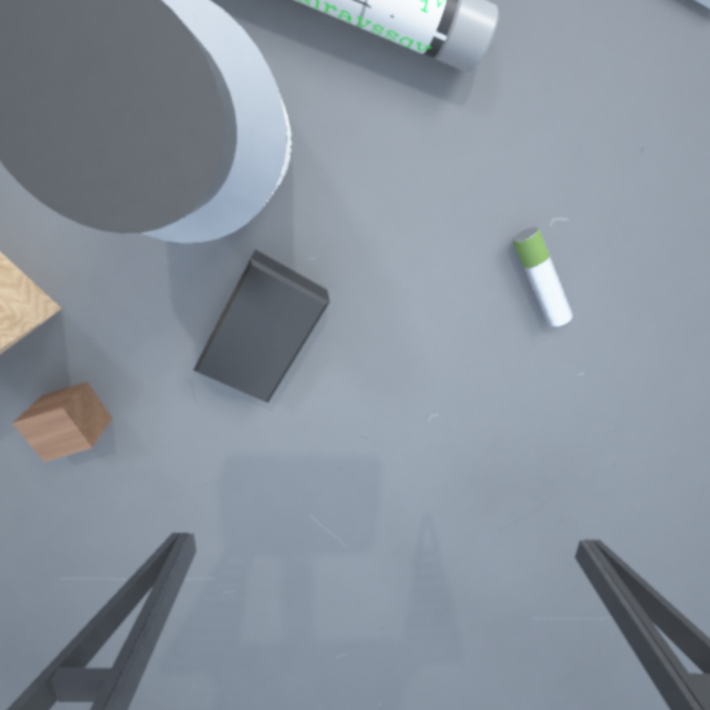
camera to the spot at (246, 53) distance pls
7.2 cm from the camera.

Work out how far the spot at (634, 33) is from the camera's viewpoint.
14.2 cm.

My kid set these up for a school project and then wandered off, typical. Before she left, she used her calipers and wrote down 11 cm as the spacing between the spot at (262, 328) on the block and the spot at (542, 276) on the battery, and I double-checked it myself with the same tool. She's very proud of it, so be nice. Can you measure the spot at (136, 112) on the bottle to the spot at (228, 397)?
I get 14 cm.

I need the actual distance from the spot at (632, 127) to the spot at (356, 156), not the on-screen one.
It comes to 10.2 cm.

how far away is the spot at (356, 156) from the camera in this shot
14.3 cm from the camera.

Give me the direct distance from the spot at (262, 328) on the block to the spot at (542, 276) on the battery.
11 cm, going by the figure you gave.

